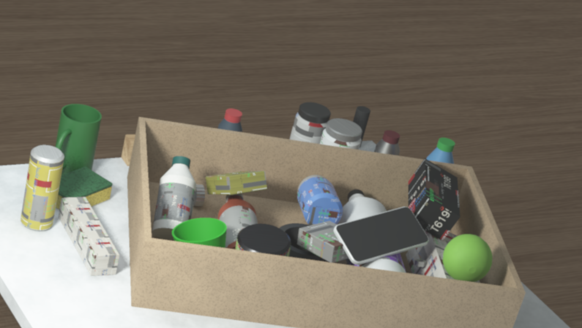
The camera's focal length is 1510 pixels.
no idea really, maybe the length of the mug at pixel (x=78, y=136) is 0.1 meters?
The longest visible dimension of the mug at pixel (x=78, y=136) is 0.12 meters.
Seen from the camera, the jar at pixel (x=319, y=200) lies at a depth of 2.5 meters.
